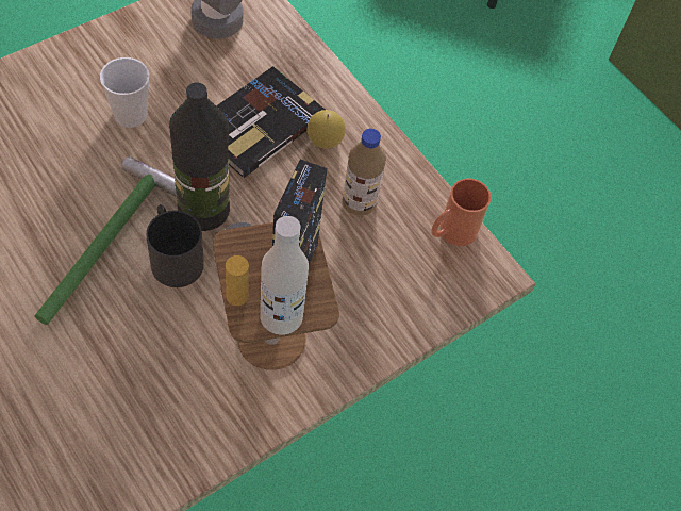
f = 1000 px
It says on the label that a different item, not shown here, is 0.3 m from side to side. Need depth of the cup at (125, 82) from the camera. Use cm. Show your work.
True span ≈ 7.3 cm
Edge pixels: (104, 92), (148, 92)
Apparent span = 148 - 104 = 44 px
Distance = focal length · true span / apparent span = 1000 · 7.3 / 44 = 165.9 cm
